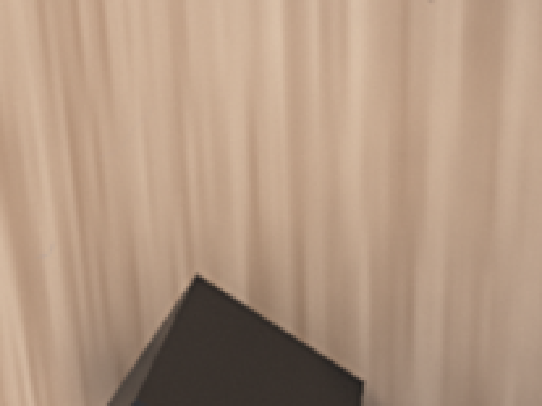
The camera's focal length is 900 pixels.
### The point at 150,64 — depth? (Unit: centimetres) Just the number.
14.1

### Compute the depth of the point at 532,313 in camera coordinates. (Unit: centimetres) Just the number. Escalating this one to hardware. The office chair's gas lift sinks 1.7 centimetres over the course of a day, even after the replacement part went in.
14.9

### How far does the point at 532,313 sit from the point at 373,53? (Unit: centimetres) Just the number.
4.9

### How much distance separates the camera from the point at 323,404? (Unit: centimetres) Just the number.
14.8

